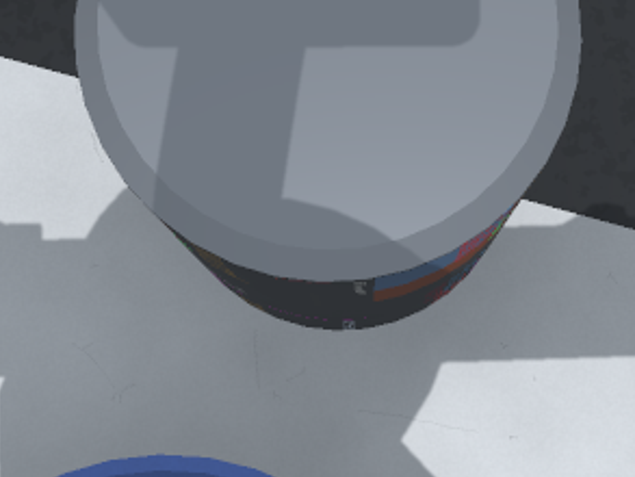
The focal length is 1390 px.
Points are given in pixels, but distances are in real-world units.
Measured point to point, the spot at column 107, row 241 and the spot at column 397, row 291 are 99 mm apart.
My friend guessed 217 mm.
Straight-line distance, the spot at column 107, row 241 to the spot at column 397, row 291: 99 mm.
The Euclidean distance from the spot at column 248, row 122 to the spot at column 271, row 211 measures 13 mm.
